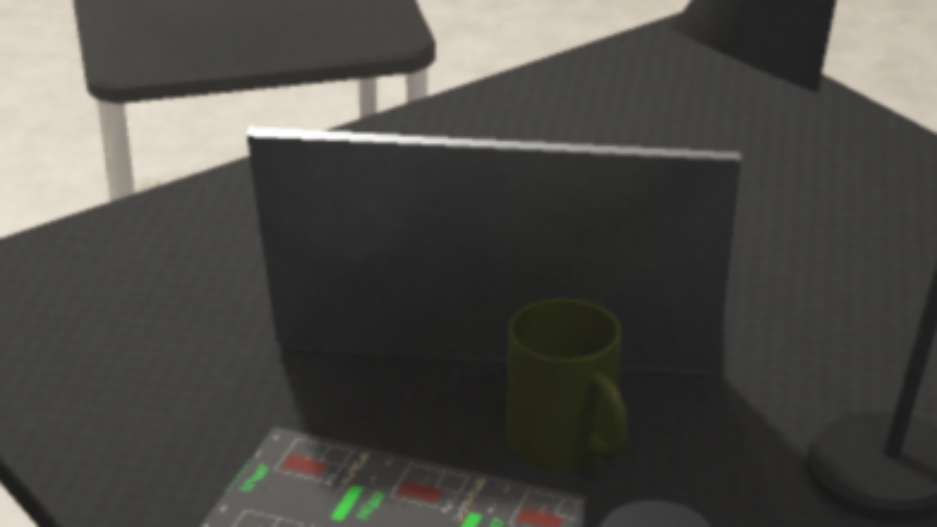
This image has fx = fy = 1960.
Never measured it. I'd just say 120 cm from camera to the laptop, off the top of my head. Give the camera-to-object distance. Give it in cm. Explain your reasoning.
Physical size ≈ 32.8 cm
Edge pixels: (261, 240), (728, 264)
Apparent size = √((728 − 261)² + (264 − 240)²) = 468 px
Distance = focal length × physical size / apparent size = 1960 × 32.8 / 468 = 137.4 cm
